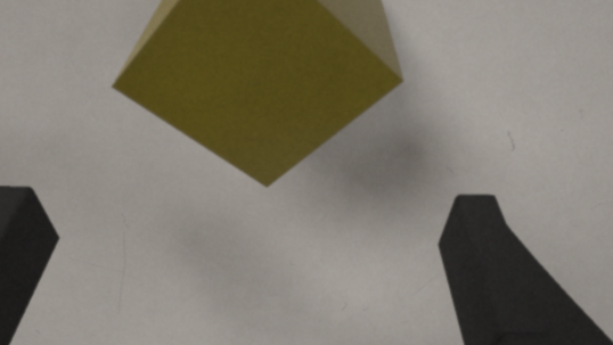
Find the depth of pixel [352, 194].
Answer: 137mm.
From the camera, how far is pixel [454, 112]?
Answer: 117mm.
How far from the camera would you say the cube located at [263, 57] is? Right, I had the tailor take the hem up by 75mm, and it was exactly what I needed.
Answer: 69mm.
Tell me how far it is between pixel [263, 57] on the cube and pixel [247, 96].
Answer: 8mm.
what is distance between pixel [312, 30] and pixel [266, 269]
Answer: 112mm.
